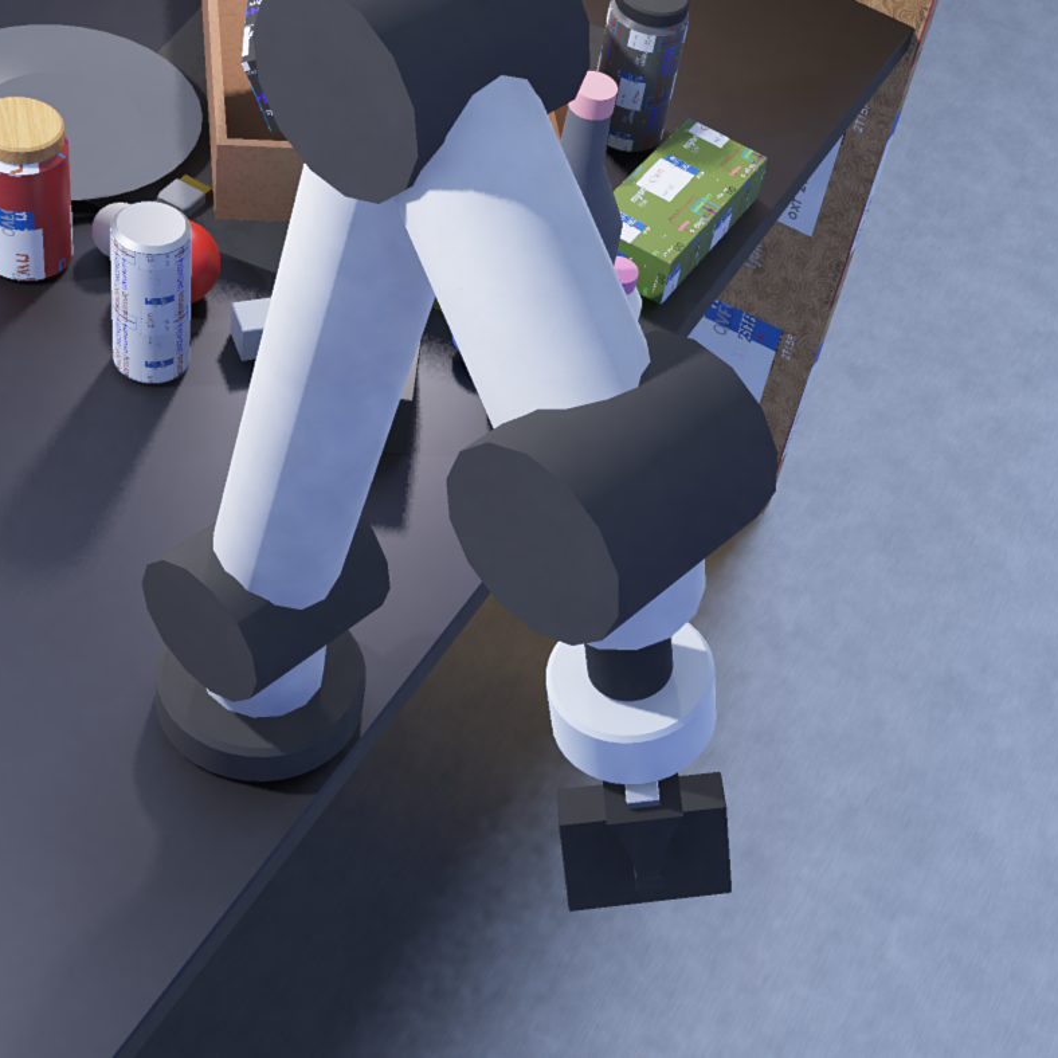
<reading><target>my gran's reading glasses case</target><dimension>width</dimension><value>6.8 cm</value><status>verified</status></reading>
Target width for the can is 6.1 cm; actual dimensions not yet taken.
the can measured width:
5.2 cm
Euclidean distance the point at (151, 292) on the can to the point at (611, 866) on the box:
57.7 cm
